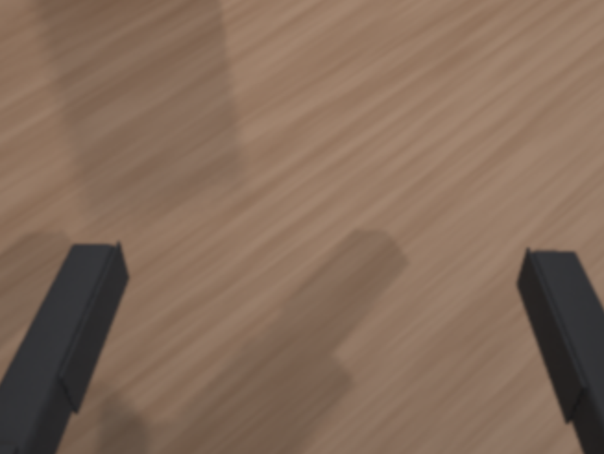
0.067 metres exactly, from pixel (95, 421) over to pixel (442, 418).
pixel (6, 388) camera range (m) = 0.076
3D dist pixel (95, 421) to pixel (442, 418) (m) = 0.067
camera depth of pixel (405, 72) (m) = 0.127
